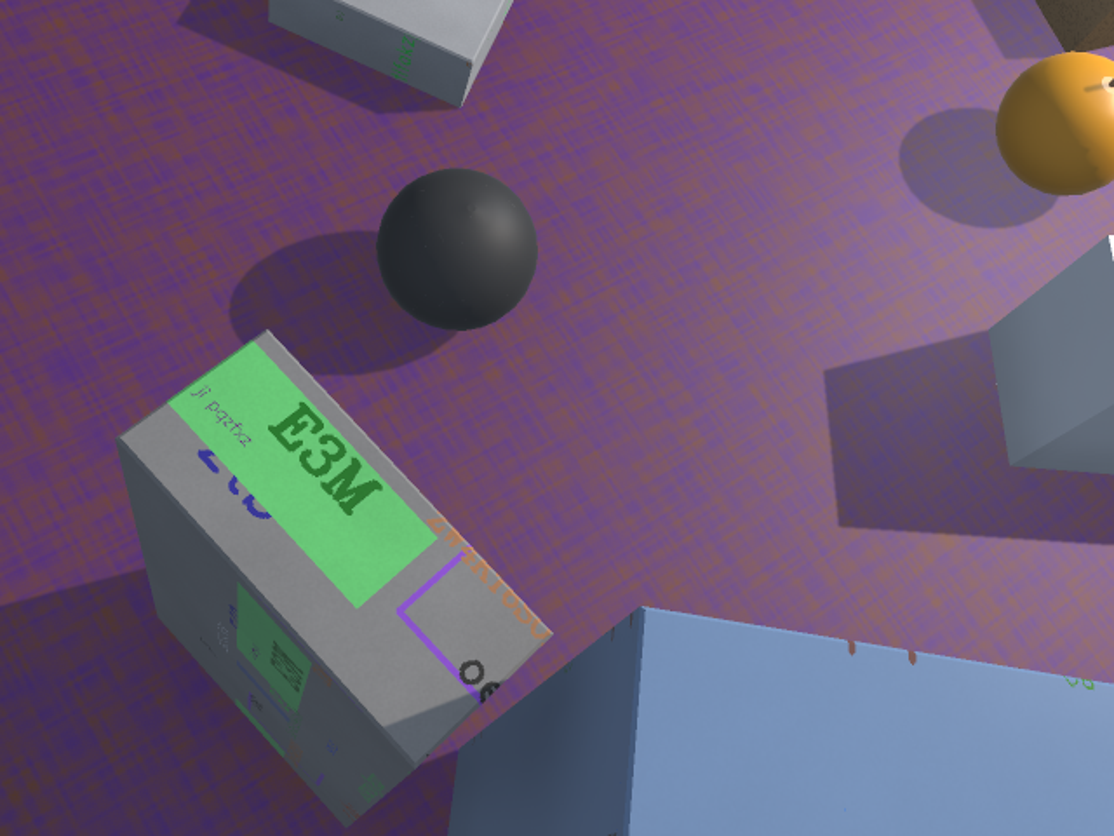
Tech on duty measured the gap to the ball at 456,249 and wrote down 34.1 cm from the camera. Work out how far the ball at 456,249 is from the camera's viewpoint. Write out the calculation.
Distance from the camera ≈ 34.1 cm (as stated)
There's nothing to calculate: the depth is 34.1 cm.
